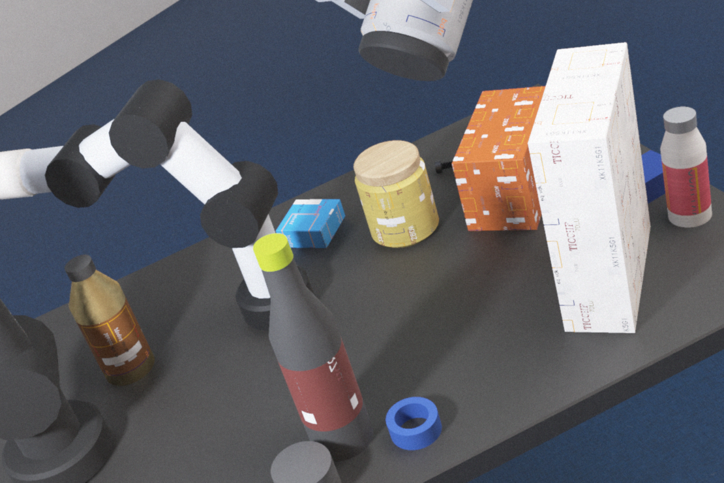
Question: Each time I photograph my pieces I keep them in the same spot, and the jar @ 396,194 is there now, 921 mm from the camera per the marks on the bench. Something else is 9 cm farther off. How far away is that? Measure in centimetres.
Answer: 101.1 cm

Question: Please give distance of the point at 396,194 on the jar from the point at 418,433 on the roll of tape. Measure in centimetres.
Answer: 25 cm

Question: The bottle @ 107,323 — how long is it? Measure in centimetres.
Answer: 12.5 cm

